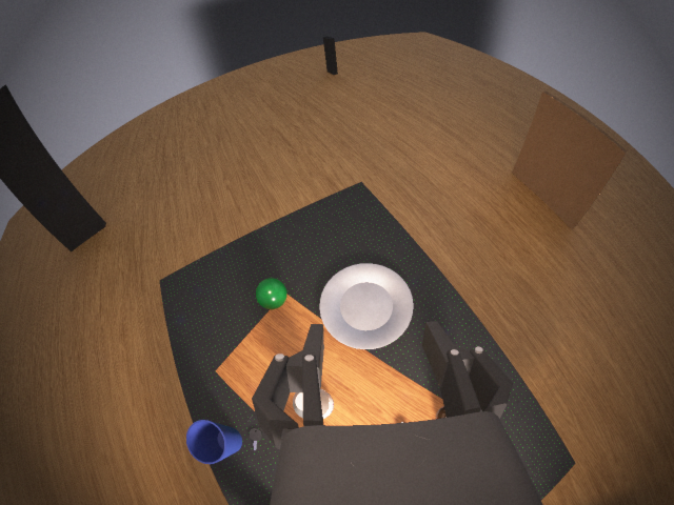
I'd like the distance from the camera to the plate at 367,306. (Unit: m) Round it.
About 0.57 meters.

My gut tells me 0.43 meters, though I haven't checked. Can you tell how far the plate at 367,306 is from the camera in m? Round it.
About 0.57 meters from the camera.

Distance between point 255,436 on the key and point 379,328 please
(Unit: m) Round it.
Approximately 0.33 meters.

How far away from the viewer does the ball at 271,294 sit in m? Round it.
0.54 meters, roughly.

